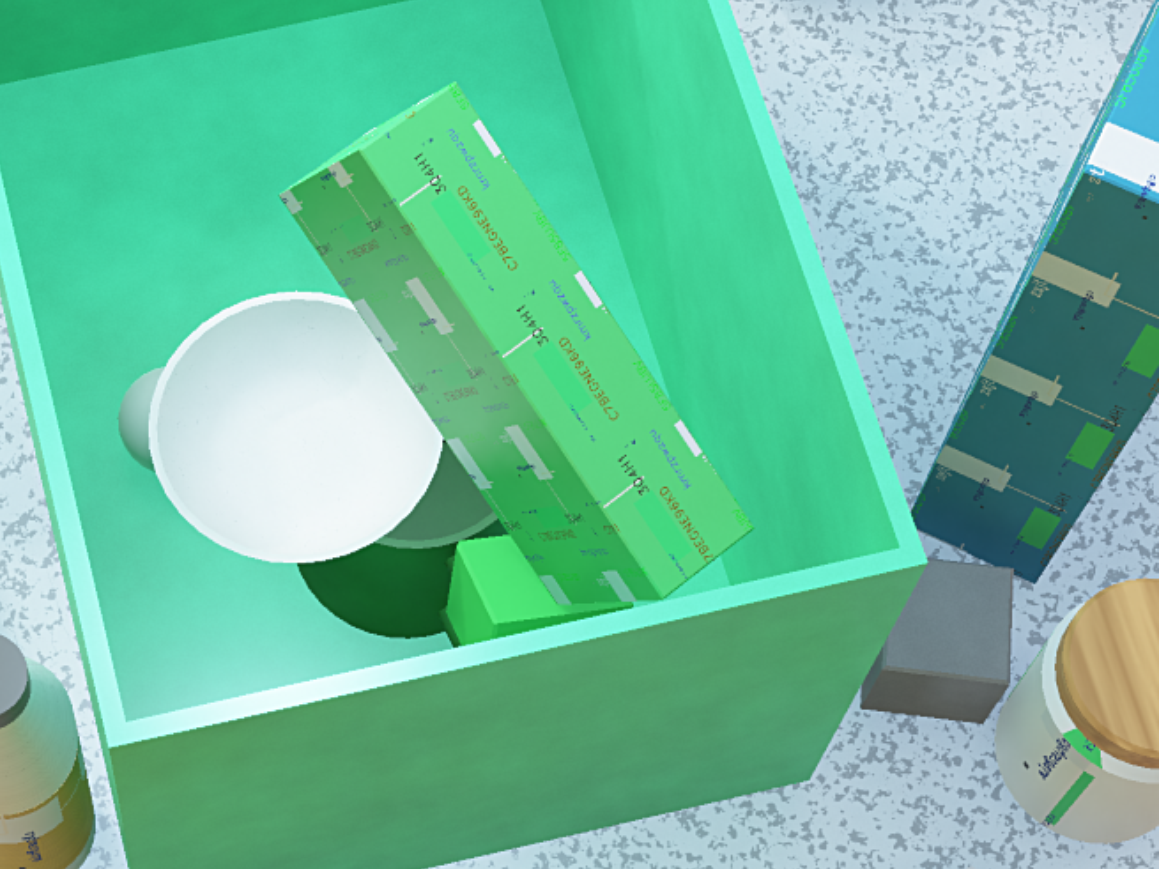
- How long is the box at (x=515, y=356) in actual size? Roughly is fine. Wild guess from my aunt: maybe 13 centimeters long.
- 17 centimeters
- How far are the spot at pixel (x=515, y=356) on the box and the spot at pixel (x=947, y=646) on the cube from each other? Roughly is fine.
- 26 centimeters
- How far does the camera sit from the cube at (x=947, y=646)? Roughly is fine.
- 106 centimeters
